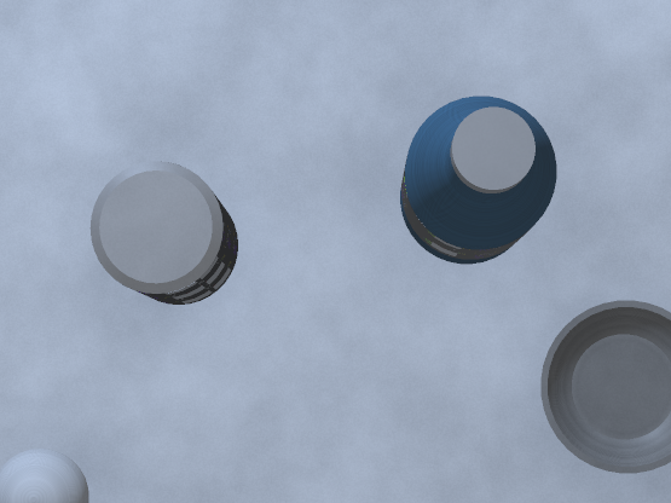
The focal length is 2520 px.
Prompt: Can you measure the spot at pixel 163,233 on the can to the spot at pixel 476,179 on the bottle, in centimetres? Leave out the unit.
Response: 15.5

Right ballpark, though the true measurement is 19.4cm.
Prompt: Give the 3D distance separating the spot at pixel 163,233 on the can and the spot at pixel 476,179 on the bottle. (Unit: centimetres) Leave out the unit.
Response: 19.4

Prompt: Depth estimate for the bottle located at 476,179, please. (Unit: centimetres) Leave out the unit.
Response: 113.2

